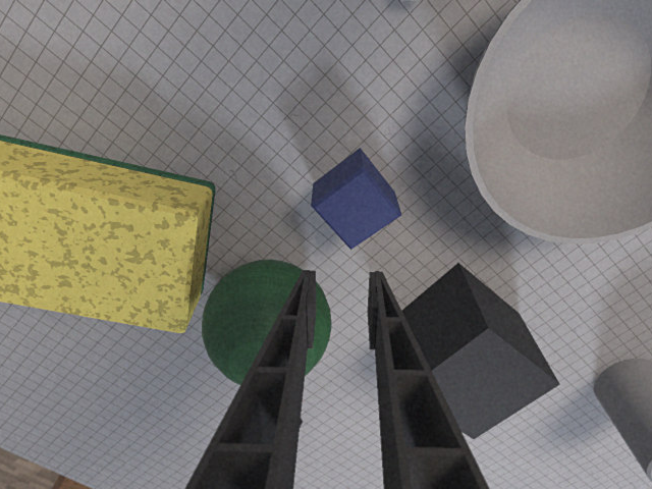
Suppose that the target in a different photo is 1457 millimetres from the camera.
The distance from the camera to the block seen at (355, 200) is 200 millimetres.
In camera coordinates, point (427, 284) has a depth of 259 millimetres.
